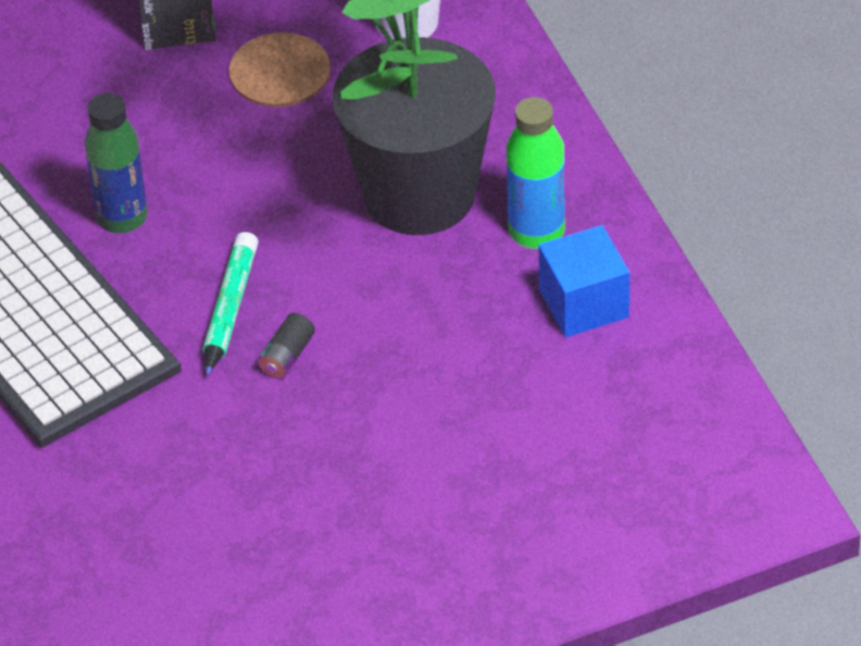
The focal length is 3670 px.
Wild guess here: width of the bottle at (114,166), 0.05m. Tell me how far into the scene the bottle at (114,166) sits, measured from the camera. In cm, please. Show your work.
Physical size ~ 4.2 cm
Opposite edges: (88, 166), (140, 159)
Apparent size = sqrt((140 - 88)**2 + (166 - 159)**2) = 52 px
Depth = focal length * physical size / apparent size = 3670 * 4.2 / 52 = 296.4 cm
